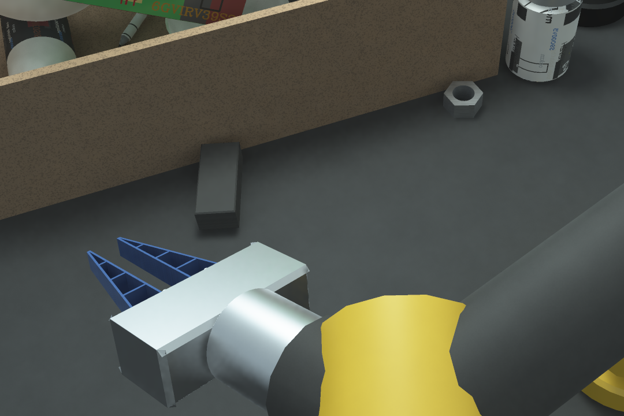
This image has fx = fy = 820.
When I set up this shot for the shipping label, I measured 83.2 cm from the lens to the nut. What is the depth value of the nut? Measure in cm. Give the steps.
Depth = 83.2 cm (from the question)
Answer: 83.2 cm
